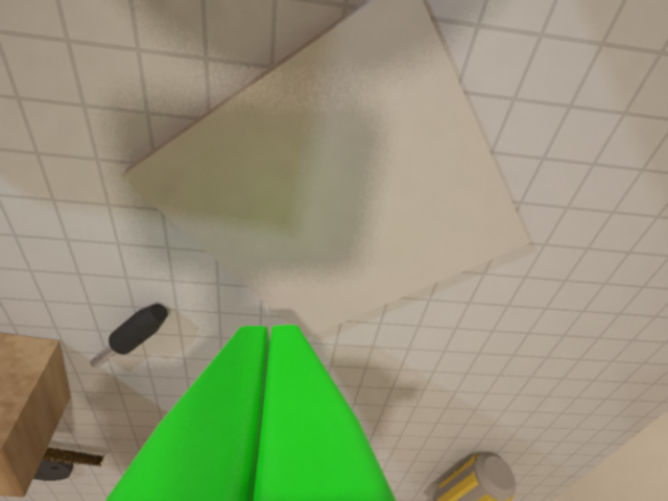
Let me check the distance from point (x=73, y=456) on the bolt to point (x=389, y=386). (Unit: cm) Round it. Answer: 15
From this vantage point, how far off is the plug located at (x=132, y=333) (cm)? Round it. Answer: 14
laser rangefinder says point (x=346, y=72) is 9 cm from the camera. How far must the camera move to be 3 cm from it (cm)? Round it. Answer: 6
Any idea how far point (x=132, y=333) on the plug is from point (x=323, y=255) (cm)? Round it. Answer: 7
